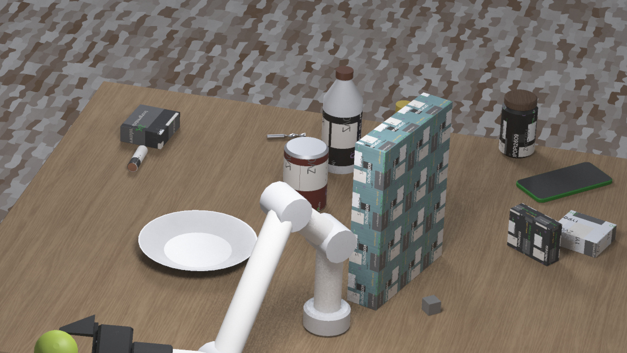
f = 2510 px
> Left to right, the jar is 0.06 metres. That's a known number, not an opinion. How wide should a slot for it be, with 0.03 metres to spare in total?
0.09 metres
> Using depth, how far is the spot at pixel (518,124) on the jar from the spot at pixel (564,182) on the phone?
~0.13 metres
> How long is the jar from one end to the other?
~0.12 metres
